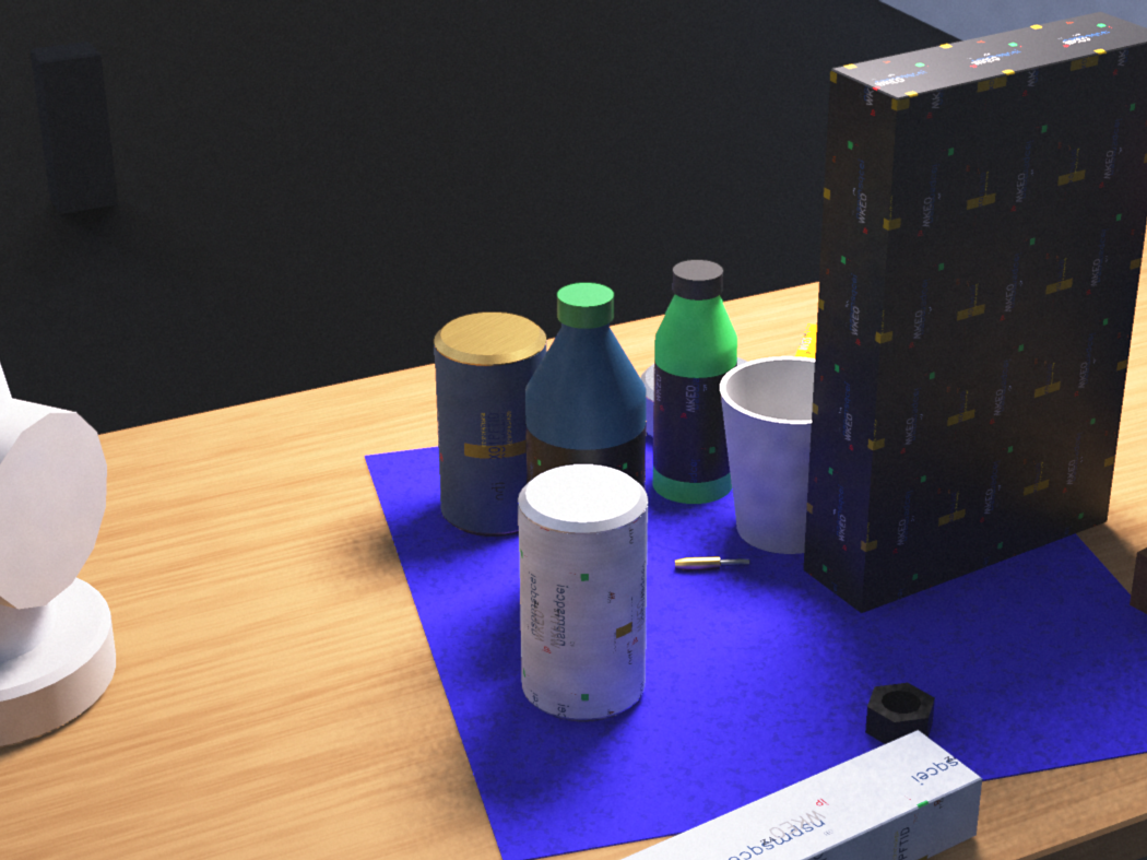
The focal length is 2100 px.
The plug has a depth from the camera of 122.9 cm.
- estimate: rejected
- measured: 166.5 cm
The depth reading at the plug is 166.5 cm.
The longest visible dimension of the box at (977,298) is 42.3 cm.
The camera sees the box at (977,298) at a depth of 154.4 cm.
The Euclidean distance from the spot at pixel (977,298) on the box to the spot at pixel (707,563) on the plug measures 30.5 cm.
